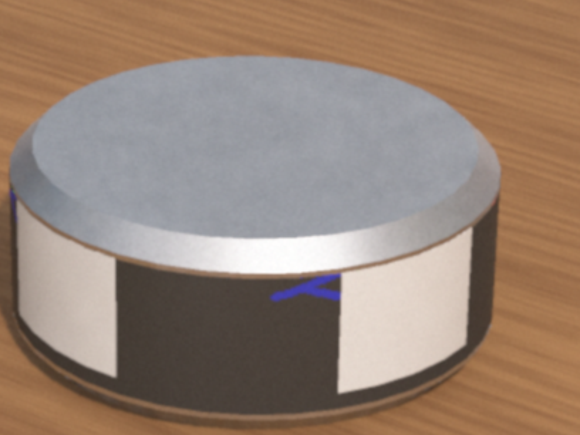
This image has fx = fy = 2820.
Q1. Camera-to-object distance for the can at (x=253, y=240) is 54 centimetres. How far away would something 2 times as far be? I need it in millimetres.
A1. 1080 millimeters

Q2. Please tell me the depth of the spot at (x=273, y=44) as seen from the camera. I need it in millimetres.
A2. 740 millimeters

